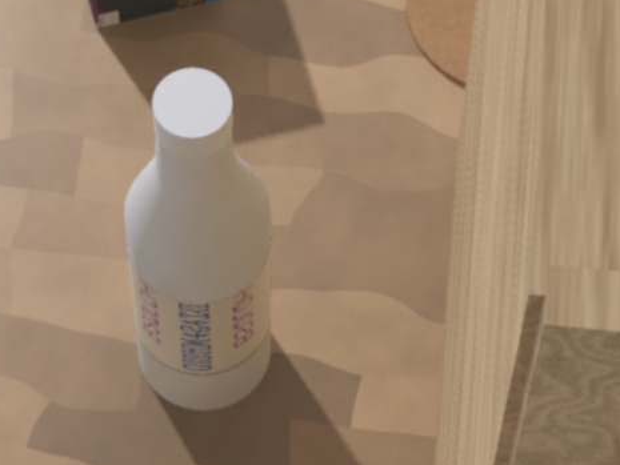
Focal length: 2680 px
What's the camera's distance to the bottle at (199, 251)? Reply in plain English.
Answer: The bottle at (199, 251) sits 1.071 meters from the camera.
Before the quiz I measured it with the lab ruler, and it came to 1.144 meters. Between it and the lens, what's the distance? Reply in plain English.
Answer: Measured from the camera, the bottle at (199, 251) is 1.144 meters away.
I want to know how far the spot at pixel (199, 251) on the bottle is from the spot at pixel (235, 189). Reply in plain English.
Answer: The segment joining the spot at pixel (199, 251) on the bottle and the spot at pixel (235, 189) has a length of 0.032 meters.
